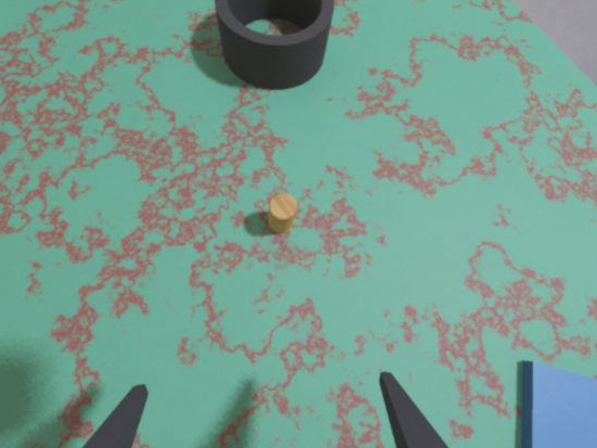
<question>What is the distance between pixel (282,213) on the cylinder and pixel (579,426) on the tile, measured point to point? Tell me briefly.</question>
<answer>That's roughly 235 millimetres.</answer>
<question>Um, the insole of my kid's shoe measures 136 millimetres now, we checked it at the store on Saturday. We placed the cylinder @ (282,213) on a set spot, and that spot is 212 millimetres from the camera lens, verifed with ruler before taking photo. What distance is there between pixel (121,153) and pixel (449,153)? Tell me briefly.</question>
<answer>It comes to 267 millimetres.</answer>
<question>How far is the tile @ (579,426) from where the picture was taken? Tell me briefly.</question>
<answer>The camera is 210 millimetres from the tile @ (579,426).</answer>
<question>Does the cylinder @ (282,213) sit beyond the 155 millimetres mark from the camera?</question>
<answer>Yep.</answer>
